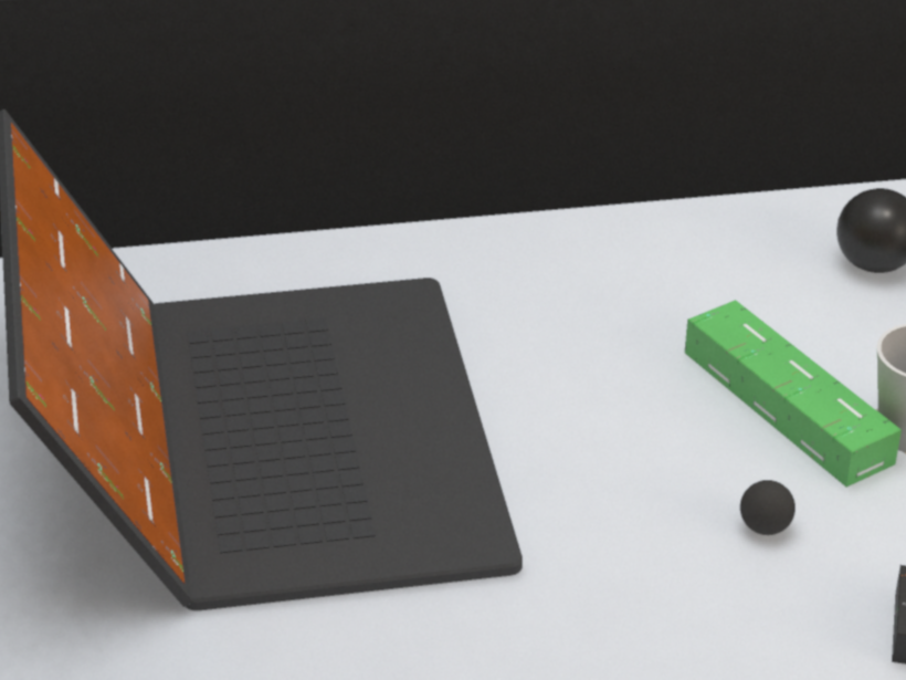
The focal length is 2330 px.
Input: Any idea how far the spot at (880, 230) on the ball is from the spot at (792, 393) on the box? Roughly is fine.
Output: 21 centimeters
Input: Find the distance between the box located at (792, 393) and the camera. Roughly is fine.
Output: 176 centimeters
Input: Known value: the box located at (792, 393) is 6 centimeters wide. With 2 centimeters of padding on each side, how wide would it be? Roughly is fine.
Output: 10 centimeters
